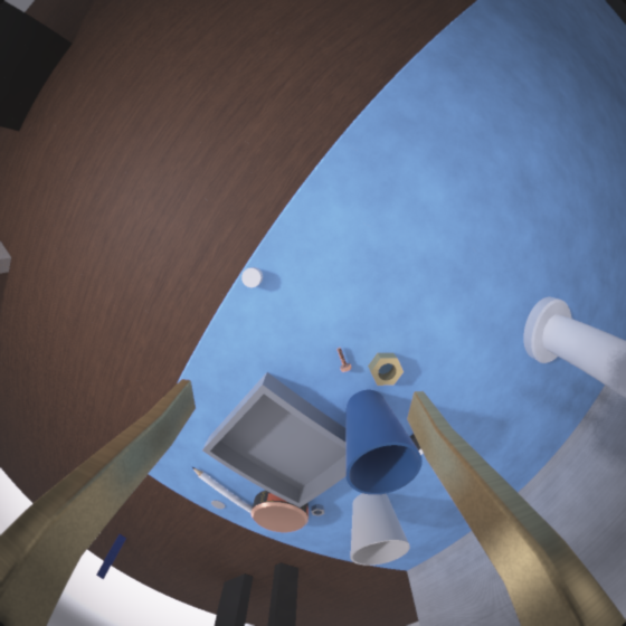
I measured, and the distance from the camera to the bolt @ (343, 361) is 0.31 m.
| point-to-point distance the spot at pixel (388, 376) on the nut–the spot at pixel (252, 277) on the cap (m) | 0.19 |
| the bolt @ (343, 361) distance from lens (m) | 0.31 |
